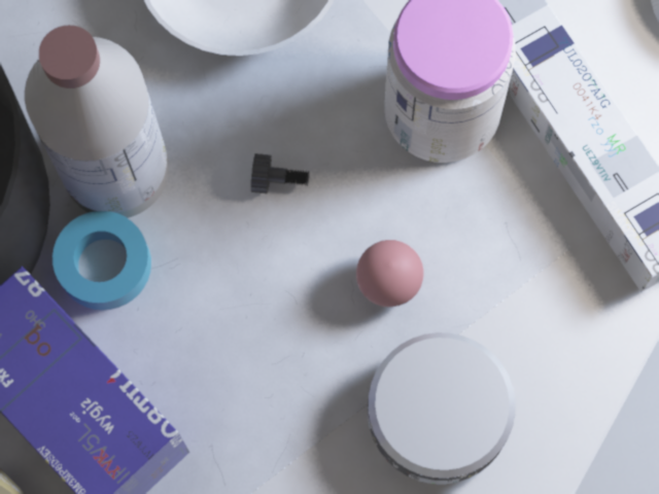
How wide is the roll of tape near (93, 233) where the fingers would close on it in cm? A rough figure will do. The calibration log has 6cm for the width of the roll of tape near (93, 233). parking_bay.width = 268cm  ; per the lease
6
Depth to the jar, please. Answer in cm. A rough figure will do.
100
